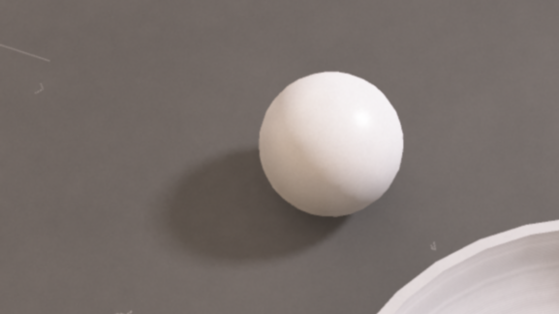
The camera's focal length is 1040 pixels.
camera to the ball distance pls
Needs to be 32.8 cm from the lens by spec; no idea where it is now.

28.4 cm.

